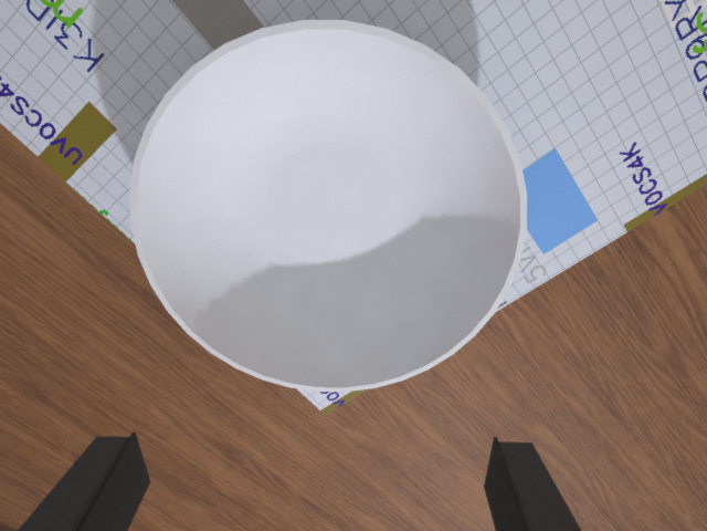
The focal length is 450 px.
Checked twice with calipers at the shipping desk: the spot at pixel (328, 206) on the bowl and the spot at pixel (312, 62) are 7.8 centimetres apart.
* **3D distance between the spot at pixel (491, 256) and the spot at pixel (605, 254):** 9 centimetres.
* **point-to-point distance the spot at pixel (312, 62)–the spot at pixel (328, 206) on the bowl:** 7.8 centimetres.
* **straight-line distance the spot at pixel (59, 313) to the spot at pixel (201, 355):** 9.4 centimetres.
